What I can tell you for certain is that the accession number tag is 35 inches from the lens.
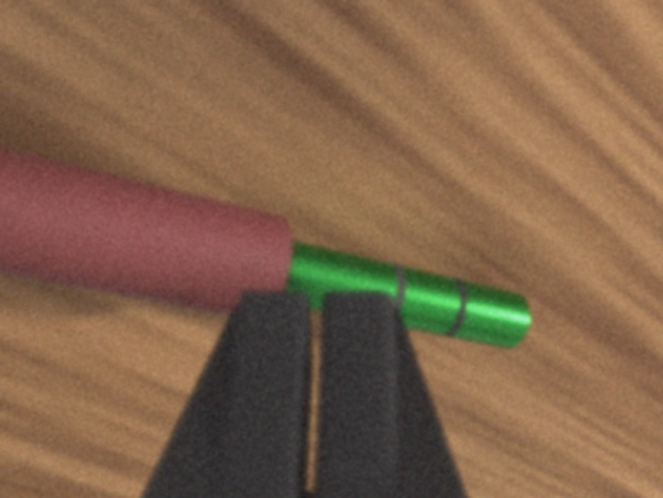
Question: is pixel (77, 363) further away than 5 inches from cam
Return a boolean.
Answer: false

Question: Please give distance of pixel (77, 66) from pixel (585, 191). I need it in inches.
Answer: about 2.1 inches

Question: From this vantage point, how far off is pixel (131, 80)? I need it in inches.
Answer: about 3.2 inches

